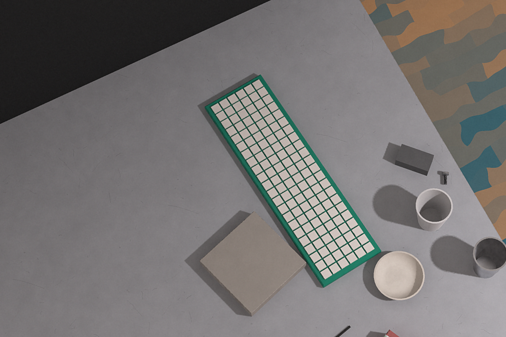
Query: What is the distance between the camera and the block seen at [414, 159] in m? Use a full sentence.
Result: Along the camera's viewing axis, the block seen at [414, 159] is 2.45 meters out.
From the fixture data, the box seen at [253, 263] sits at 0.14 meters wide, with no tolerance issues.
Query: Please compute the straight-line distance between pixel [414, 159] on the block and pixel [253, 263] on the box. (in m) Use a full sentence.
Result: In the real scene, pixel [414, 159] on the block and pixel [253, 263] on the box are separated by 0.36 meters, point to point.
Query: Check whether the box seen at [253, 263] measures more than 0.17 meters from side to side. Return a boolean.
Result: False
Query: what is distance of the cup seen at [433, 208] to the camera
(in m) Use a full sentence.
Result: The distance from the camera to the cup seen at [433, 208] is 2.4 meters.
